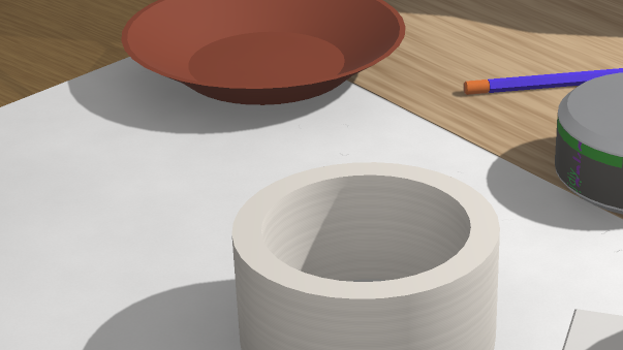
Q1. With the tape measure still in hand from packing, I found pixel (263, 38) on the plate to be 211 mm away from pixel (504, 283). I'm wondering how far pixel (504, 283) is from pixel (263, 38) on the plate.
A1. As the crow flies, pixel (263, 38) on the plate to pixel (504, 283) is 211 mm.

